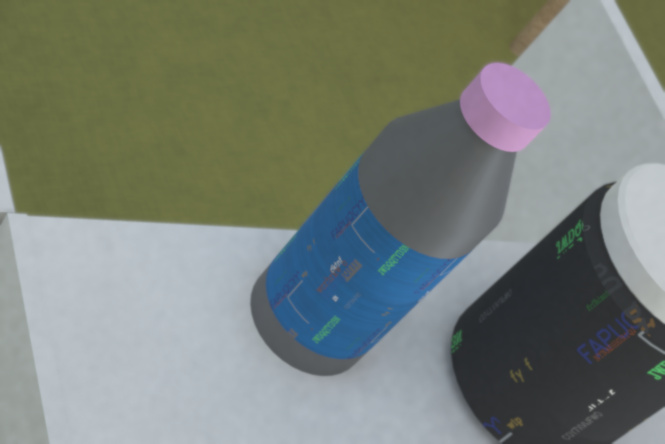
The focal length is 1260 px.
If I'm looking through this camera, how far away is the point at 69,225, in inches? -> 20.2
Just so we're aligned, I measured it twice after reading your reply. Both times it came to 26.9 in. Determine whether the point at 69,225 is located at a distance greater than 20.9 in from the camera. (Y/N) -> Y
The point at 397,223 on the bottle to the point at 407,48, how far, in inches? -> 73
